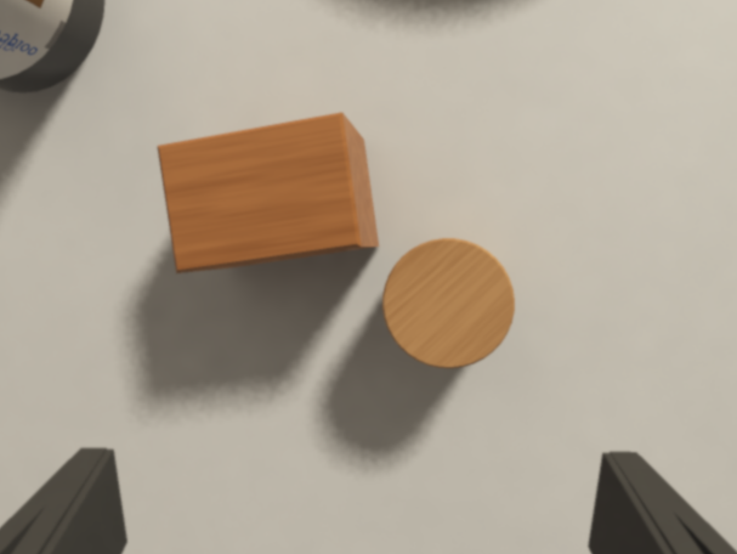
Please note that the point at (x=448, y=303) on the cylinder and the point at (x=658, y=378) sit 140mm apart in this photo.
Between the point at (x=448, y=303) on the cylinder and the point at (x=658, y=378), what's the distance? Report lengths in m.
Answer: 0.14
